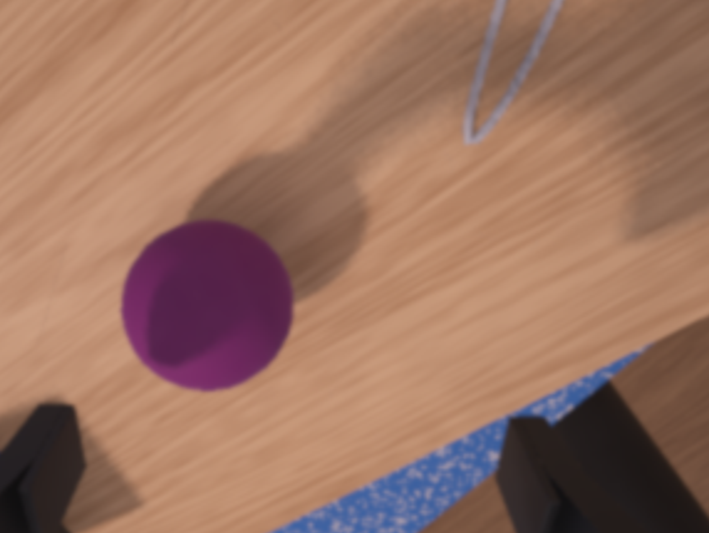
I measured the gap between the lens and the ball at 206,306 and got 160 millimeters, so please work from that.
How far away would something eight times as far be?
1280 millimeters
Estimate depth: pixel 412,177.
202 millimeters
